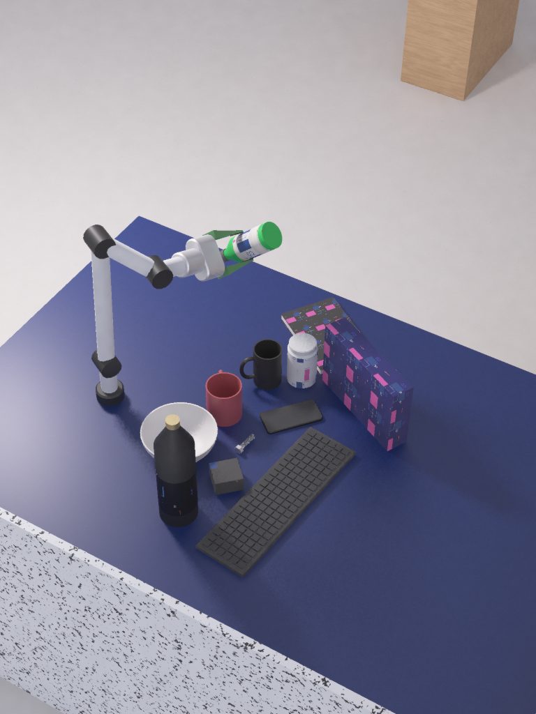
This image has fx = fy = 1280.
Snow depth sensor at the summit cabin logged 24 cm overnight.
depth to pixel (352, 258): 442 cm
